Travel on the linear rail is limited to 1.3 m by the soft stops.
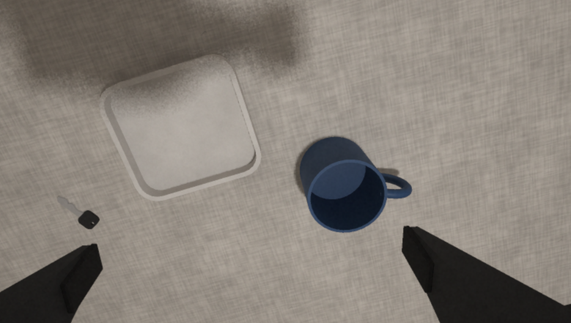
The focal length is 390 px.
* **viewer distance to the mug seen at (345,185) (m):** 0.462
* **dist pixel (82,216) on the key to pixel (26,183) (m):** 0.071
